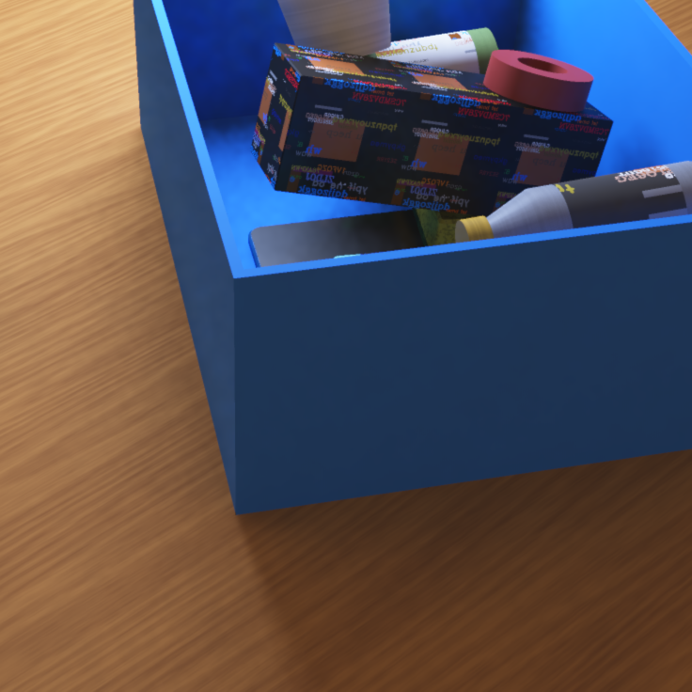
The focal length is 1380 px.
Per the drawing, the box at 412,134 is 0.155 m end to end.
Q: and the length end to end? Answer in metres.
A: 0.155
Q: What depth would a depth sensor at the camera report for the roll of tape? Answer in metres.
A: 0.6
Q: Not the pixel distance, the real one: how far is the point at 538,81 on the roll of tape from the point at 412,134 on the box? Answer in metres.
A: 0.06
